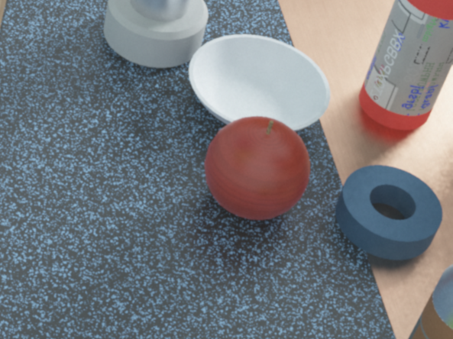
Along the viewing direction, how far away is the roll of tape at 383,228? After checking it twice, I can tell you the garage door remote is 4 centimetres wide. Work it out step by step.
Physical span ≈ 6.7 cm
Opposite edges: (342, 189), (435, 235)
Apparent span = √((435 - 342)² + (235 - 189)²) = 104 px
Focal length ≈ 1130 px
Distance from the camera = focal length · physical span / apparent span = 1130 · 6.7 / 104 = 72.8 cm
